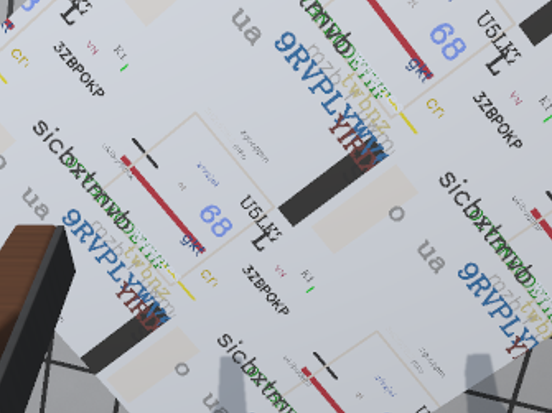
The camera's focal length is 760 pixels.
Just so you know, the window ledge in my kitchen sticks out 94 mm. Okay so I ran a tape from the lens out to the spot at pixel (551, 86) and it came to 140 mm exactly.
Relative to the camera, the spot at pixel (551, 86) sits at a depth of 140 mm.
